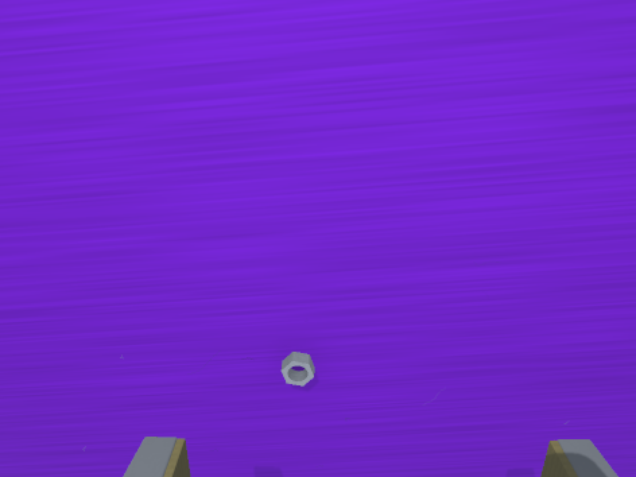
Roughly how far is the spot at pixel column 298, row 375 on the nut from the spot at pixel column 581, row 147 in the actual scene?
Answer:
Close to 11 centimetres.
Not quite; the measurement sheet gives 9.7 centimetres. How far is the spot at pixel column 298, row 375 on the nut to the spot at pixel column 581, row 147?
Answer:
Straight line: 9.7 centimetres.
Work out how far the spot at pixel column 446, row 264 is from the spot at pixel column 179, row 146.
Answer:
It comes to 7.5 centimetres.
